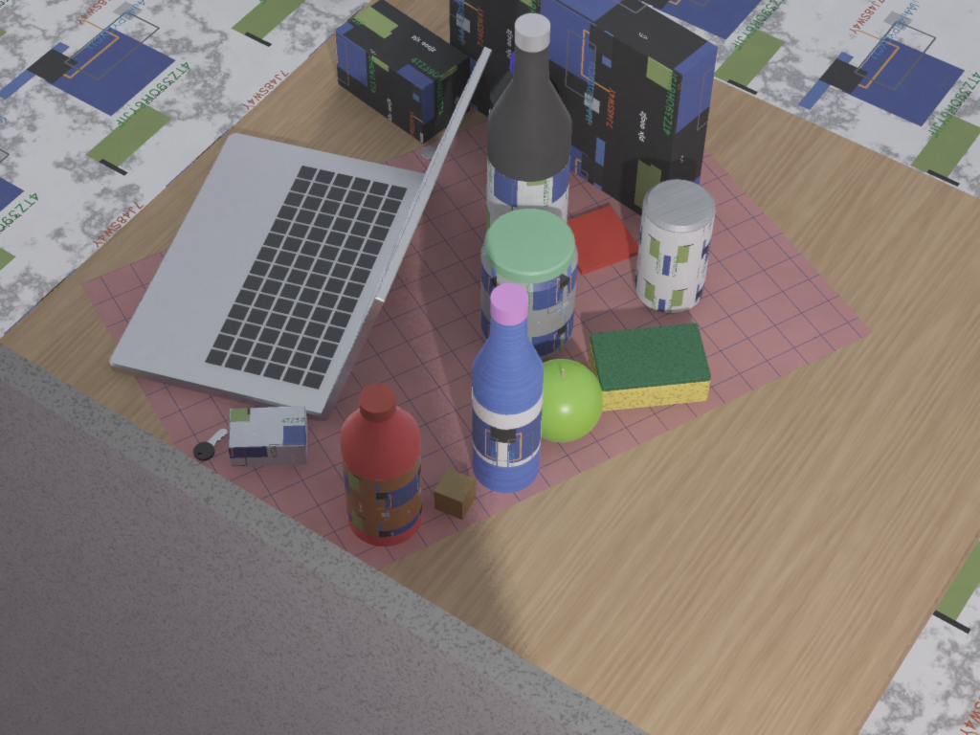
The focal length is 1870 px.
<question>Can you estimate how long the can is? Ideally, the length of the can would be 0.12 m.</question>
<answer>Roughly 0.13 m</answer>
